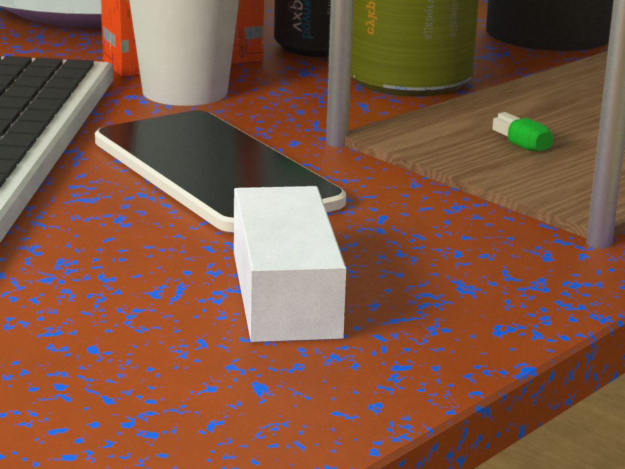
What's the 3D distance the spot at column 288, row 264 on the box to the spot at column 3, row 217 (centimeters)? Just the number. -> 16.2
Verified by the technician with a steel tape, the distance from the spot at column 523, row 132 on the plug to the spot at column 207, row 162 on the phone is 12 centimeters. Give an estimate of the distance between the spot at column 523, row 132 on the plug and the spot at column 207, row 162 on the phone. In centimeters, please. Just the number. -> 12
